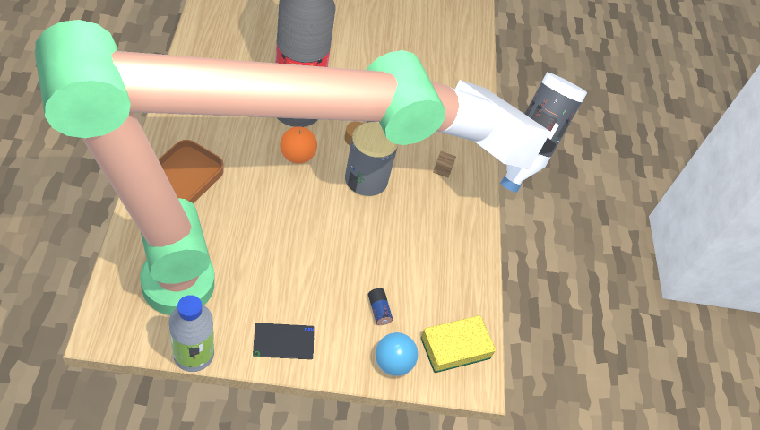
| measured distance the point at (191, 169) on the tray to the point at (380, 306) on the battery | 15.5 in |
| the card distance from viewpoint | 44.3 in |
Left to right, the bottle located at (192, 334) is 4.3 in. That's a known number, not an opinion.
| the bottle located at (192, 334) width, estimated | 4.3 in |
